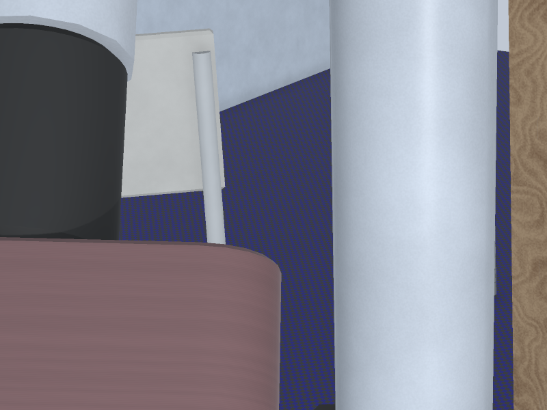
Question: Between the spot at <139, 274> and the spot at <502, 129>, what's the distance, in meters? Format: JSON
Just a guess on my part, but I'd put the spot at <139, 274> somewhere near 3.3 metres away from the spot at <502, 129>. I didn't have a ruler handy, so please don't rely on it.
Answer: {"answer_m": 4.296}

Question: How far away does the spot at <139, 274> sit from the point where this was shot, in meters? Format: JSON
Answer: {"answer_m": 0.429}

